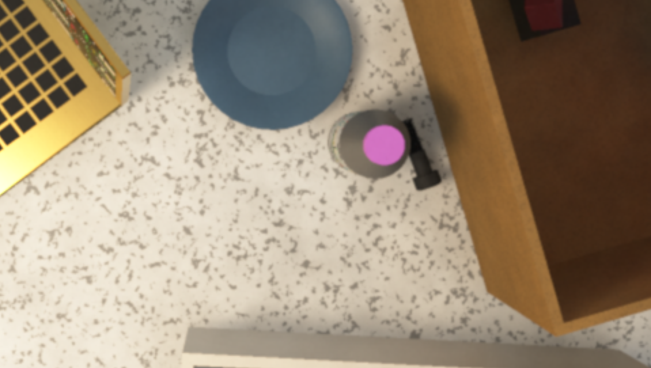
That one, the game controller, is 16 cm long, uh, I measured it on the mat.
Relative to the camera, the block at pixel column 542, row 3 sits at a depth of 93.8 cm.
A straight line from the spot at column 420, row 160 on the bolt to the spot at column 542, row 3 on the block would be 17.7 cm long.
